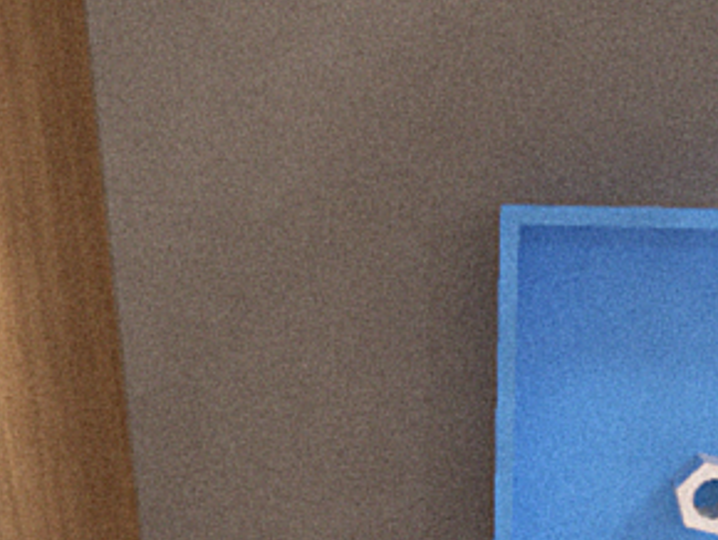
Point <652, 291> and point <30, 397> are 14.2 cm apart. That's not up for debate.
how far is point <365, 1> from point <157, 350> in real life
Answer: Point <157, 350> and point <365, 1> are 8 cm apart.
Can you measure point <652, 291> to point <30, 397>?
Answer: A string stretched from point <652, 291> to point <30, 397> would measure 14.2 cm.
